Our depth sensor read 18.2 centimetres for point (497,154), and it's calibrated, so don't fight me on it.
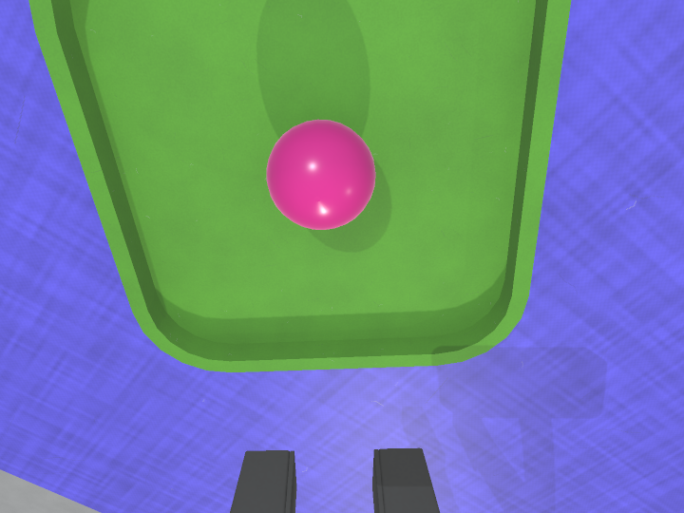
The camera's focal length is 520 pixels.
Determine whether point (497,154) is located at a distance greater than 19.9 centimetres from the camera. No
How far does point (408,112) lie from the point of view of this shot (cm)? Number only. 17.5
